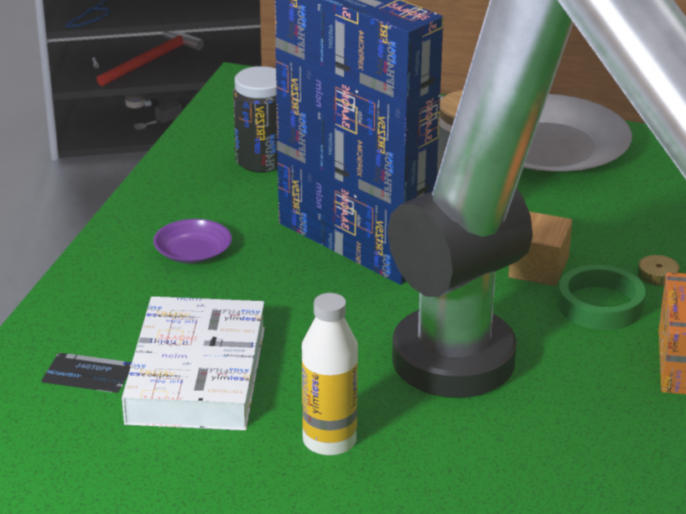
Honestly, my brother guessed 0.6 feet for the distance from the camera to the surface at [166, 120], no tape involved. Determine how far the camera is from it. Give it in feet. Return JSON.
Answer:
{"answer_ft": 13.4}
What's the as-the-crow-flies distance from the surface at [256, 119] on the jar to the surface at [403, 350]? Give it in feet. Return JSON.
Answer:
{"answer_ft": 1.5}
